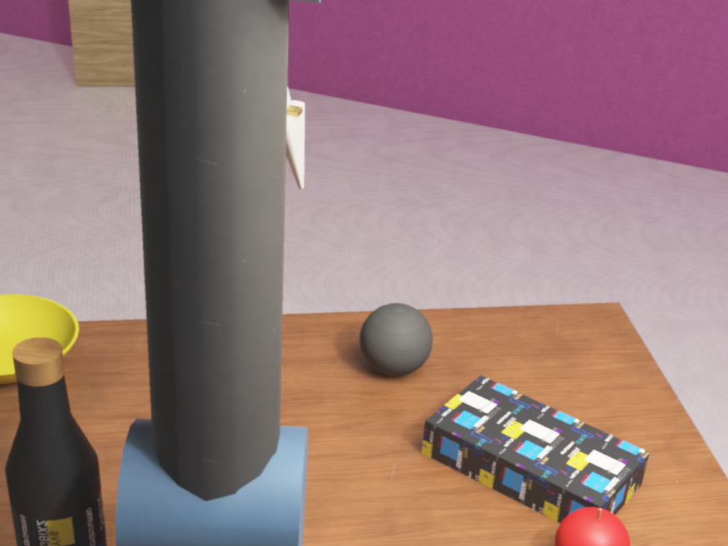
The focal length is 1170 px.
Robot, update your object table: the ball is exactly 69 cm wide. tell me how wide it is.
It looks closer to 69mm, so I'd double-check that 69 cm.
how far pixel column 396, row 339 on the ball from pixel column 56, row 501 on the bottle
About 408mm
